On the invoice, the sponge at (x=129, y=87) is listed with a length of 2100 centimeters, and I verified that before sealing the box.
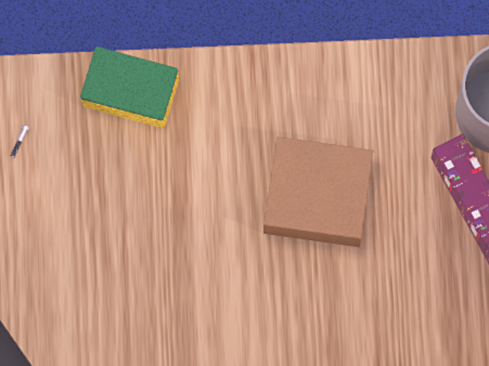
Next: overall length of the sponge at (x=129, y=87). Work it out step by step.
2100 centimeters can't be right, so I'll go by the picture.
Distance from the camera ≈ 241.6 cm
Opposite edges: (86, 75), (172, 98)
Span in pixels = √((172 - 86)² + (98 - 75)²) = 89 px
Focal length ≈ 2380 px
Actual span = distance from the camera · span in pixels / focal length = 241.6 · 89 / 2380 = 9.0 cm
